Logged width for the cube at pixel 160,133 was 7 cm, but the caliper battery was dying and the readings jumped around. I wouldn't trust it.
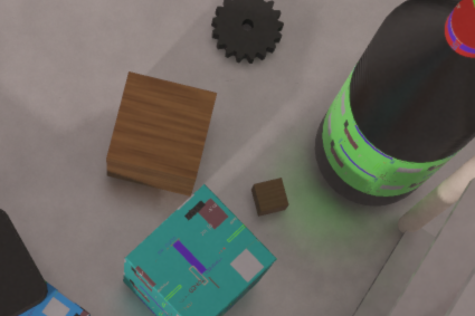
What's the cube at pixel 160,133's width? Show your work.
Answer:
Depth ≈ 99.8 cm
Endpoints: (115, 122), (204, 144)
Apparent size = √((204 − 115)² + (144 − 122)²) = 92 px
Focal length ≈ 1420 px
Physical size = depth × apparent size ÷ focal length = 99.8 × 92 ÷ 1420 = 6.5 cm
